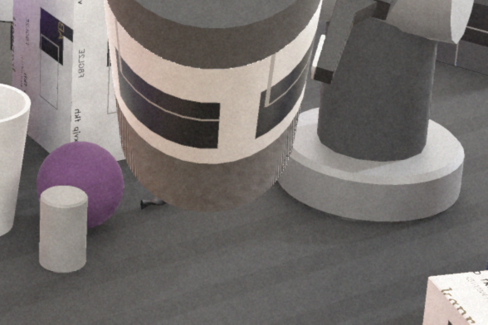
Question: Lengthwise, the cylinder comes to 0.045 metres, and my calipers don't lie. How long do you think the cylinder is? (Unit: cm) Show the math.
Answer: Real size = 4.5 cm (given)
So the length is 4.5 cm.
